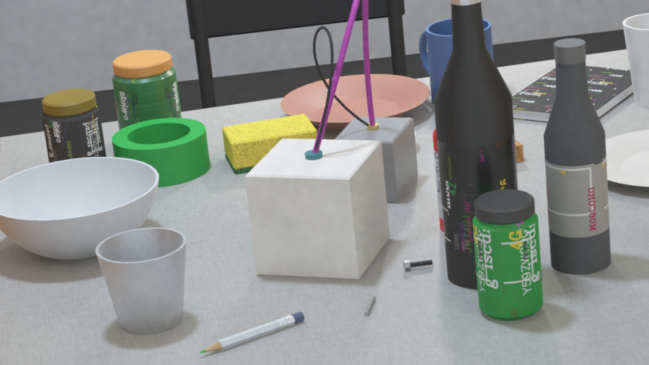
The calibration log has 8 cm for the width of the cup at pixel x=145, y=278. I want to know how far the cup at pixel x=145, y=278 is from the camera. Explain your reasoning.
Actual size = 8.0 cm (given)
Opposite edges: (105, 281), (184, 281)
Apparent size = 184 − 105 = 79 px
Focal length ≈ 1880 px
Distance = focal length × actual size / apparent size = 1880 × 8.0 / 79 = 190.4 cm
